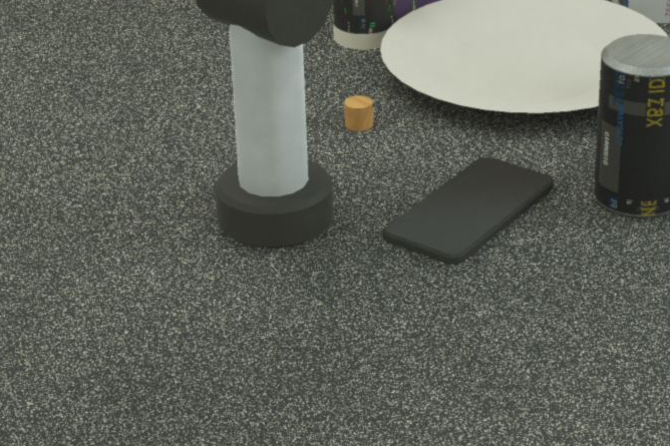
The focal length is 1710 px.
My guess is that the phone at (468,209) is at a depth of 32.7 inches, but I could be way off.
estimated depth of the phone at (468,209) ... 49.6 inches.
